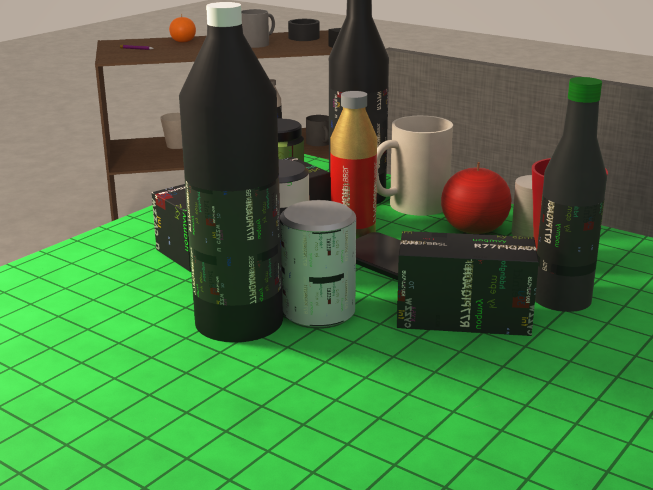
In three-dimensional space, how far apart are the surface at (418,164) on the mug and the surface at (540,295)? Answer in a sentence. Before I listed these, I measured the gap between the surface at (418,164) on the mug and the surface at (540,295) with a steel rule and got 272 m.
It looks closer to 272 millimeters, so I'd double-check that 272 m.

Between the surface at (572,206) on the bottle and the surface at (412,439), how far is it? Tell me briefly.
Around 298 millimeters.

